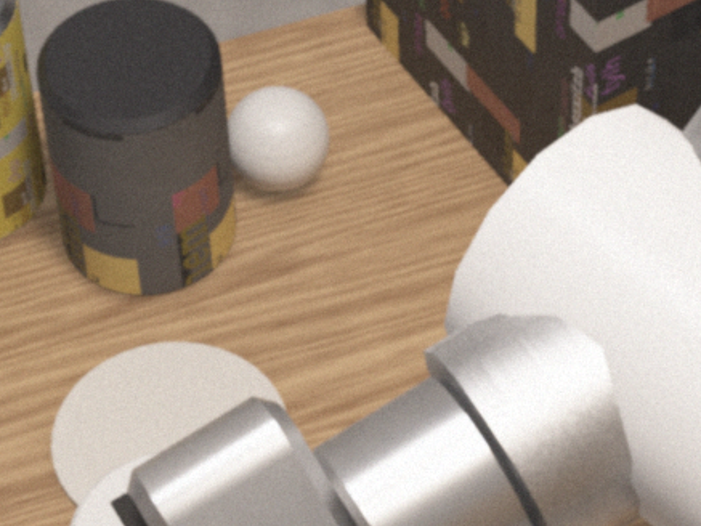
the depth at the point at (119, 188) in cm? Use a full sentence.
The point at (119, 188) is at a depth of 121.6 cm.
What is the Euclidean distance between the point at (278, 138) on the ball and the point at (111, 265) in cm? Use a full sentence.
A string stretched from the point at (278, 138) on the ball to the point at (111, 265) would measure 8.8 cm.
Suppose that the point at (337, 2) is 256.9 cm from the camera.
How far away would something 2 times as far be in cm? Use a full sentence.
Going by the figure you gave, it's 513.8 cm.
